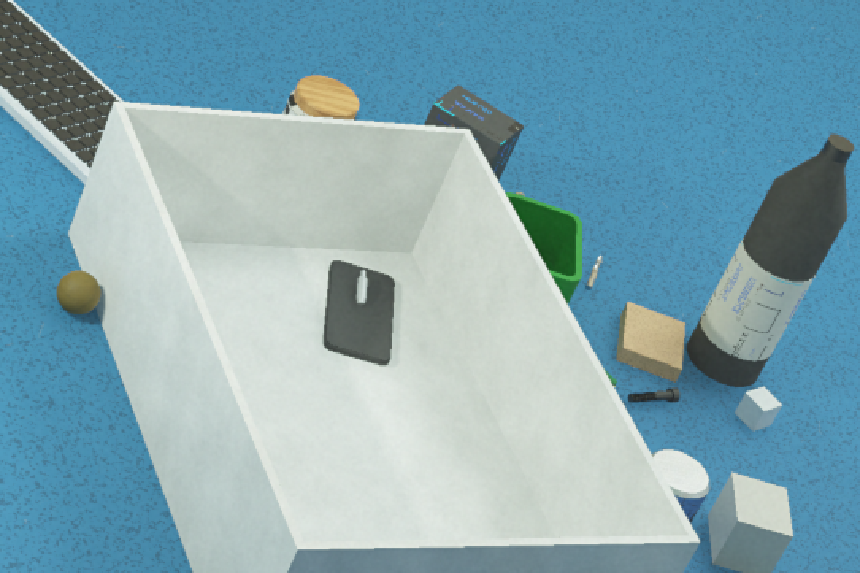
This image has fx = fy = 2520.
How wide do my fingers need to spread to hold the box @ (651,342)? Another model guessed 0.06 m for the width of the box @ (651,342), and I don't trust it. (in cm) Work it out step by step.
Depth: about 275.6 cm
Edge pixels: (620, 330), (682, 353)
Size in pixels = sqrt((682 - 620)^2 + (353 - 330)^2) = 66 px
True size = depth * size in pixels / focal length = 275.6 * 66 / 2520 = 7.2 cm
